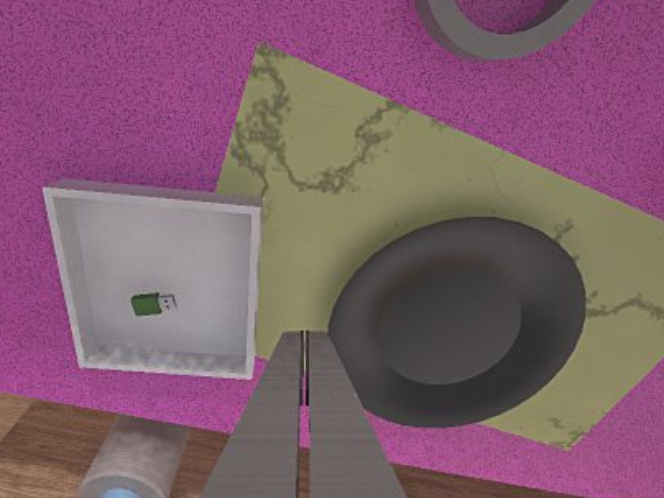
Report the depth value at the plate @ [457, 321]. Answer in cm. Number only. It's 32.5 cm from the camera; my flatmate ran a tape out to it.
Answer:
32.5
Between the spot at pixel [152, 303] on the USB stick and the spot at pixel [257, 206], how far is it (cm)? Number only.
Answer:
12.2
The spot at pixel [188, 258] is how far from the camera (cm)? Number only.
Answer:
28.6
